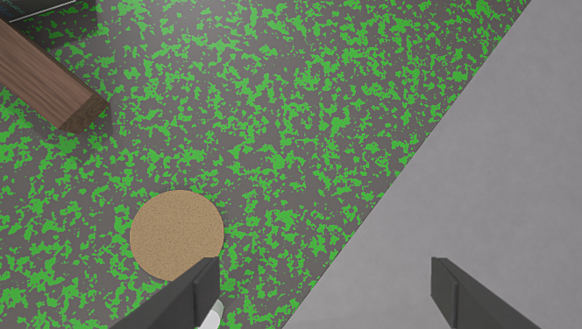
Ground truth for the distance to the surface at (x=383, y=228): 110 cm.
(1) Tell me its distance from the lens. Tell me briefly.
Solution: 110 cm from the camera.
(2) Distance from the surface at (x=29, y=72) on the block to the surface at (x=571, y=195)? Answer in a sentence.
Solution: I get 148 cm.
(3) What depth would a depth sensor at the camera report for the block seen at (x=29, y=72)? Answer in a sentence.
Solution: It's 32 cm away.
